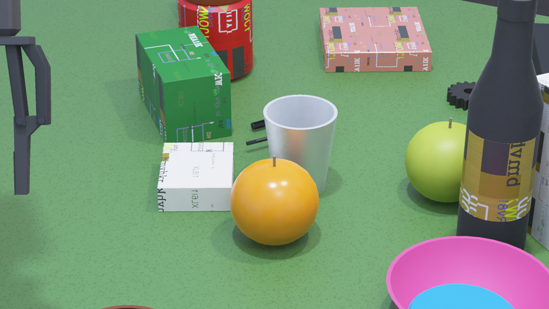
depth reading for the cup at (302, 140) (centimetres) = 100.1
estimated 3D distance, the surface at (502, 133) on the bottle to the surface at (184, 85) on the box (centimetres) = 34.3
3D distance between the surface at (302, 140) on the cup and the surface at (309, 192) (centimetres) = 6.7
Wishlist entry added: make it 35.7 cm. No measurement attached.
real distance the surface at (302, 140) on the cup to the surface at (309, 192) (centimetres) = 6.7
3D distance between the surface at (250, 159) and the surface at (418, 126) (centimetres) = 18.6
